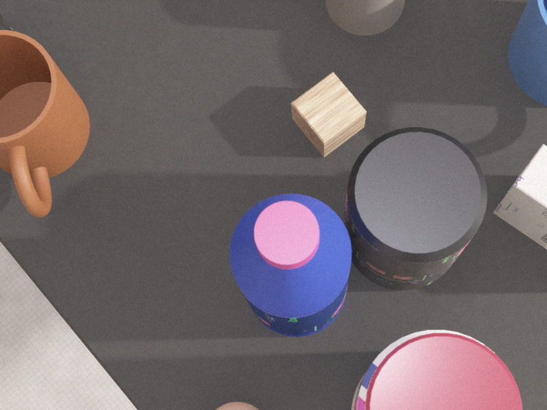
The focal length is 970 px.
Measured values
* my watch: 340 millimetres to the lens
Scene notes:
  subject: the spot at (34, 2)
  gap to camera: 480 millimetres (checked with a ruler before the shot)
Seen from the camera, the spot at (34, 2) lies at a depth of 480 millimetres.
